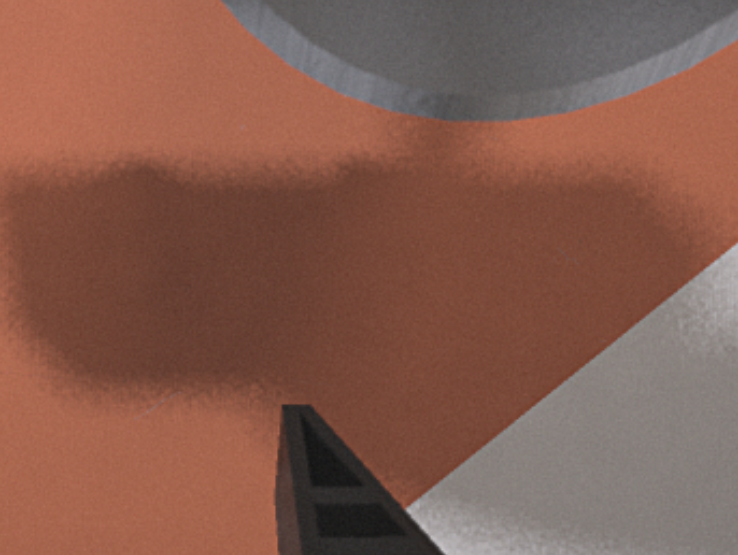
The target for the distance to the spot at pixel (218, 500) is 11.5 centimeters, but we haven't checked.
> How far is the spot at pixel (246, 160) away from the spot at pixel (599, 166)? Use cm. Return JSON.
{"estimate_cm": 8.5}
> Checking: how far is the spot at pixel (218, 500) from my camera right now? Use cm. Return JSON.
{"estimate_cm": 26.9}
